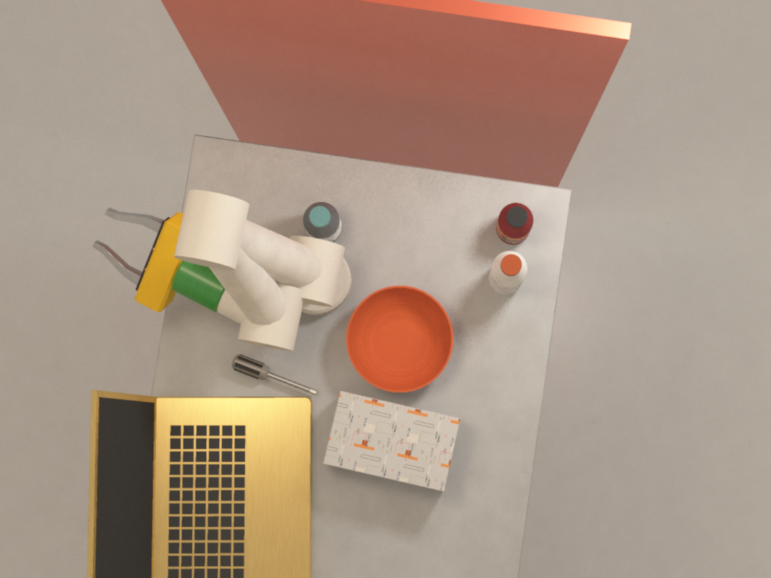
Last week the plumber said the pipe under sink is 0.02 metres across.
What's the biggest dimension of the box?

Roughly 0.18 metres.

